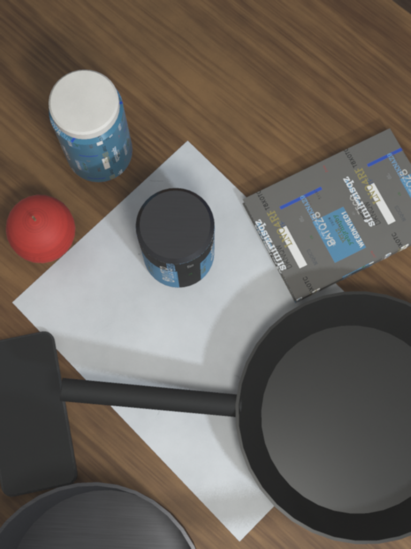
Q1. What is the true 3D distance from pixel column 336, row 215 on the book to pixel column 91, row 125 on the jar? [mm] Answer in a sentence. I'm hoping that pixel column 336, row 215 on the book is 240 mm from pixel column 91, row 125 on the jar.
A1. It's about 275 mm.

